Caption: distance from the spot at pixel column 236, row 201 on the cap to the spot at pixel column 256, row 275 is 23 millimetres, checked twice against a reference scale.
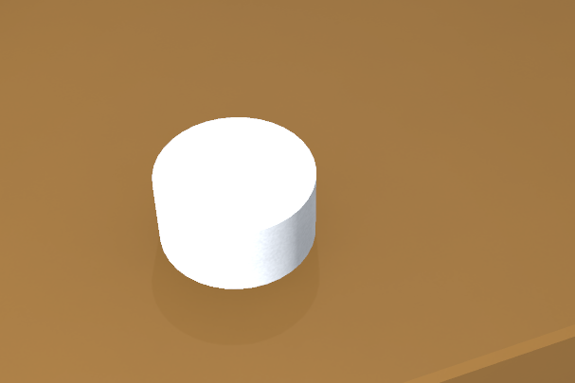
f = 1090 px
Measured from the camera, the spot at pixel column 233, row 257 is 308 millimetres away.
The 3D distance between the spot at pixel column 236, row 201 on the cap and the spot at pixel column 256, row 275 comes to 23 millimetres.
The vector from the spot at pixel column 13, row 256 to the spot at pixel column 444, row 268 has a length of 130 millimetres.
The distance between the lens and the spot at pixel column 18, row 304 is 315 millimetres.
